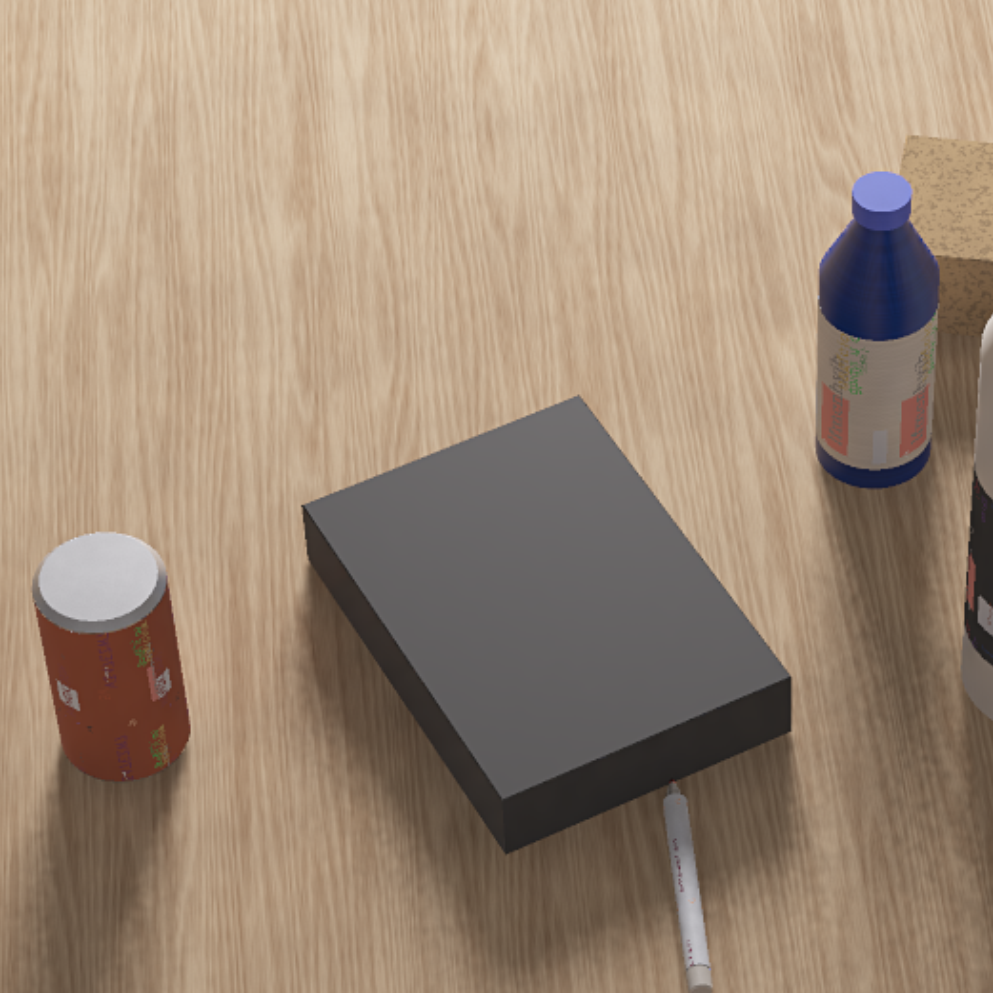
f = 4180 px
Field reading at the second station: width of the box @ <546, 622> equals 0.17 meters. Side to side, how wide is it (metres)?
0.17 meters
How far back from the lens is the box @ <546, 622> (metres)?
2.11 meters
